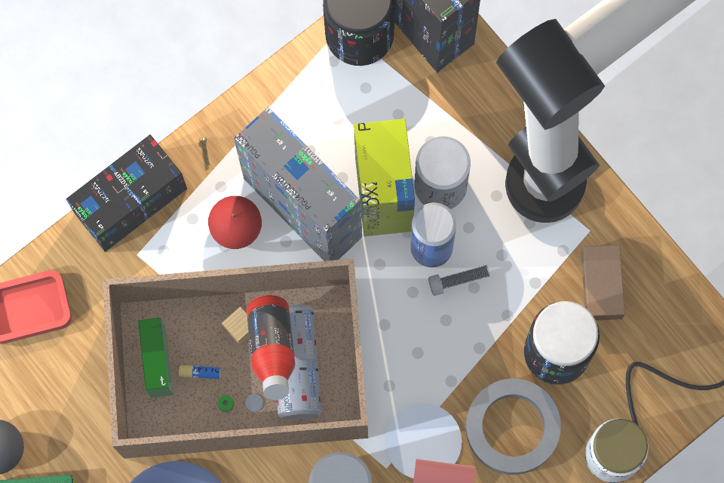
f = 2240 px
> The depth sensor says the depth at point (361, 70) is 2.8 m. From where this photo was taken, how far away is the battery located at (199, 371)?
The camera is 2.7 m from the battery located at (199, 371).
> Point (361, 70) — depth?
The depth is 2.8 m.
